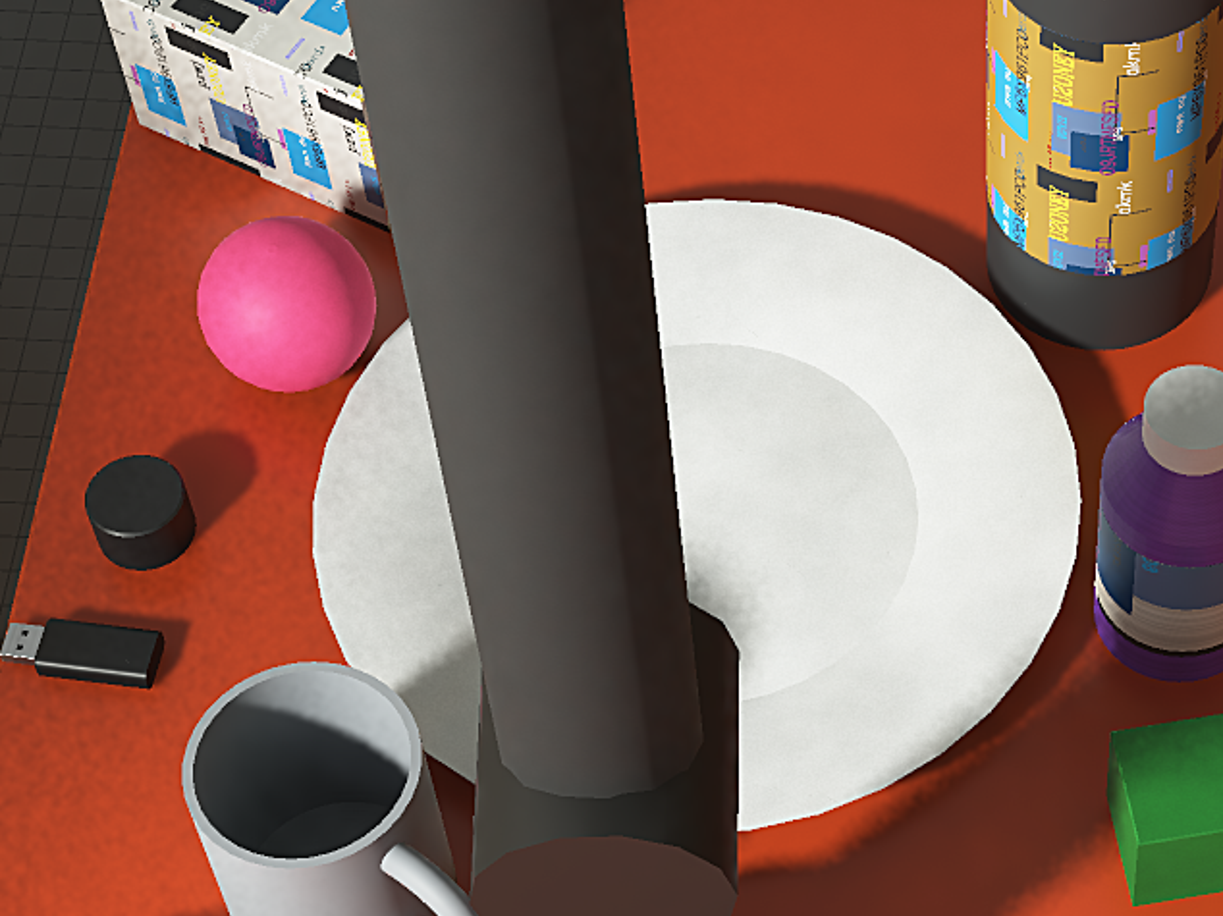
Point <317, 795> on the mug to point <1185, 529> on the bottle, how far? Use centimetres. 27.4 cm
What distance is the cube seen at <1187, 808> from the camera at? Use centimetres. 102.3 cm
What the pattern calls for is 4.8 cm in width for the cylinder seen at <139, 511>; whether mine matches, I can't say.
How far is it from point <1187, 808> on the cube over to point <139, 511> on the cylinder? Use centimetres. 34.5 cm
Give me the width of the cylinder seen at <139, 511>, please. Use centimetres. 3 cm
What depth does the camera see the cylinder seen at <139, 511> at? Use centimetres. 109.9 cm
